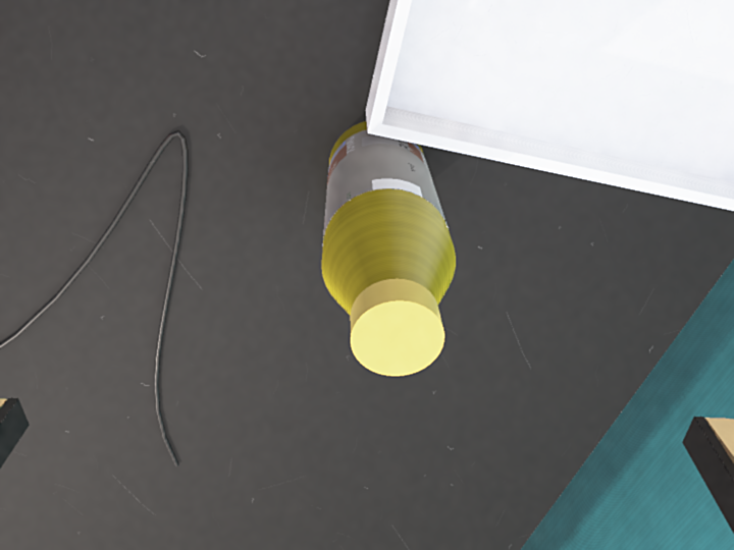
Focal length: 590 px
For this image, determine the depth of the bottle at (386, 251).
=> about 20.1 cm
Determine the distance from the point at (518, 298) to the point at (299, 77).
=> about 18.6 cm
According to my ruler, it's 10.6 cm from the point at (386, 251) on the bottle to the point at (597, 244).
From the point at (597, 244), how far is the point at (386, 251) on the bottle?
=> 10.6 cm
